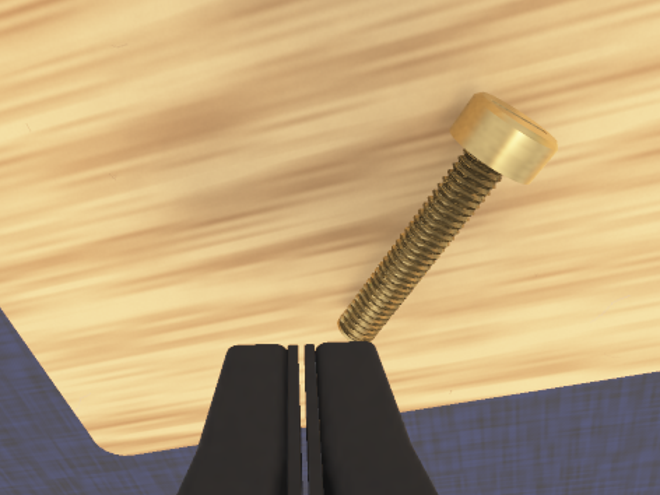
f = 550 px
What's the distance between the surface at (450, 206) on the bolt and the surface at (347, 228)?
Close to 3.2 centimeters.
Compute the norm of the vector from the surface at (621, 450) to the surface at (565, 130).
It's about 13.4 centimeters.
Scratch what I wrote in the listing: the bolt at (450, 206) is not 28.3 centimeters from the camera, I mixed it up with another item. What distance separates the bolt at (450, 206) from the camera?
The depth is 13.7 centimeters.
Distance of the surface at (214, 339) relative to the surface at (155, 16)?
That's roughly 9.8 centimeters.
